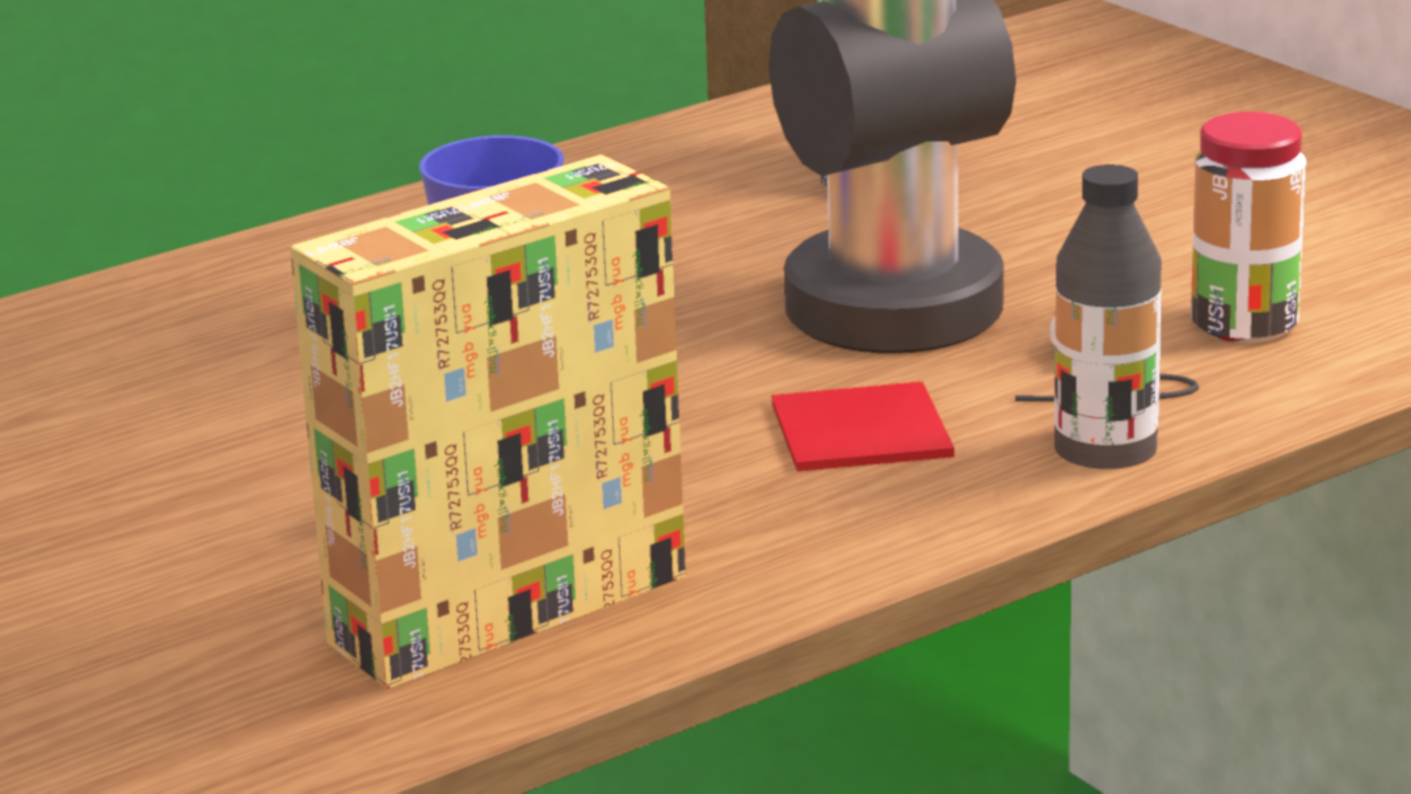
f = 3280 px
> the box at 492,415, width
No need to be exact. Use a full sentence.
Measured across, the box at 492,415 comes to 0.2m.
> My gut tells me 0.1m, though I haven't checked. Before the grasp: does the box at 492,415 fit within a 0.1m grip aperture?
No
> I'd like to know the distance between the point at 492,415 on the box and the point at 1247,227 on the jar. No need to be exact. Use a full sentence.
The distance from the point at 492,415 on the box to the point at 1247,227 on the jar is 0.5m.
